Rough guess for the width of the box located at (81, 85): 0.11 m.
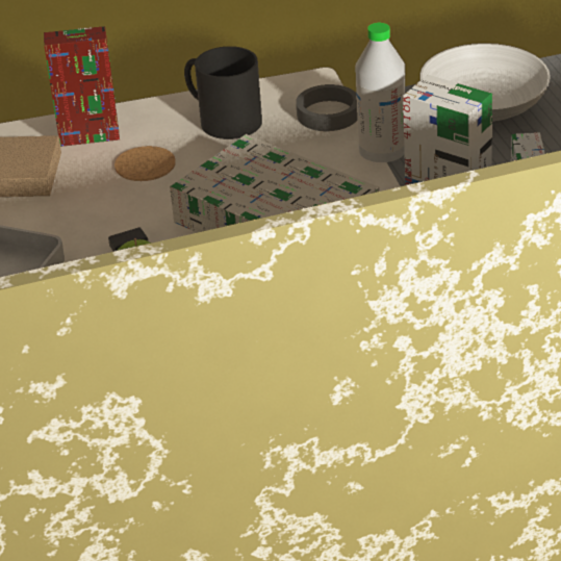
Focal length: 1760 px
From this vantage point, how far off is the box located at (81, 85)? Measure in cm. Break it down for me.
Actual size ≈ 8.5 cm
Edges: (51, 90), (112, 82)
Apparent size = √((112 − 51)² + (90 − 82)²) = 62 px
Depth = focal length × actual size / apparent size = 1760 × 8.5 / 62 = 241.3 cm
